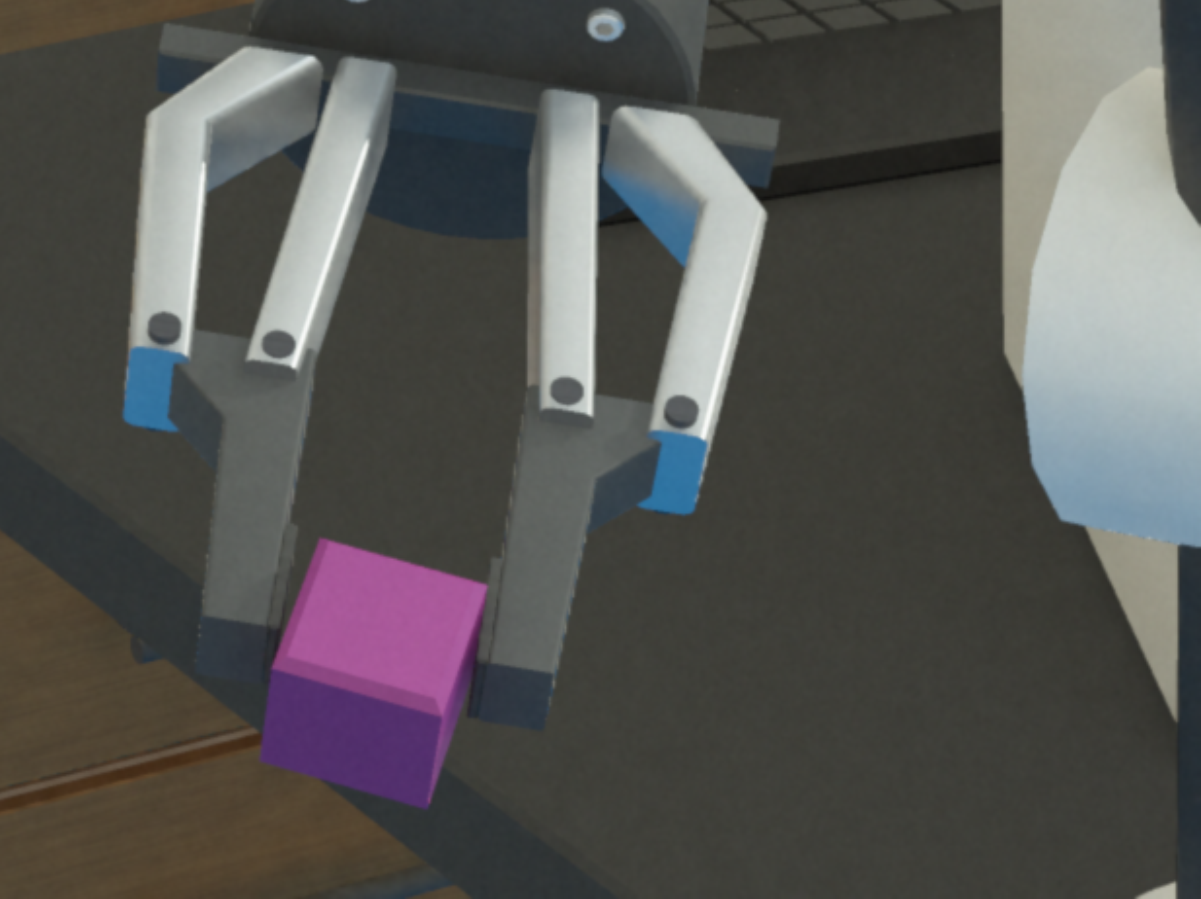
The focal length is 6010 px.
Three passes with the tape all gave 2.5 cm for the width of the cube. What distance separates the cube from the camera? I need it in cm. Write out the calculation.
True span = 2.5 cm (from the question)
Endpoints: (280, 646), (463, 699)
Span in the image = √((463 − 280)² + (699 − 646)²) = 191 px
Depth = focal length × true span ÷ span in the image = 6010 × 2.5 ÷ 191 = 78.7 cm
